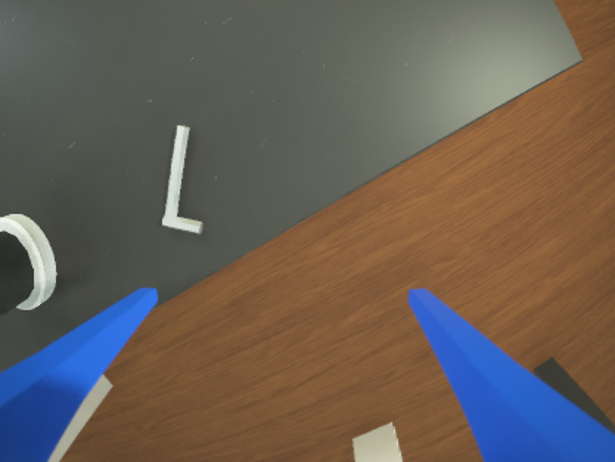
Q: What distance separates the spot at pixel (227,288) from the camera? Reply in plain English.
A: 125.5 centimetres.
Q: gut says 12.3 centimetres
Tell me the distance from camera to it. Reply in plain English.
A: Maybe 125.5 centimetres.
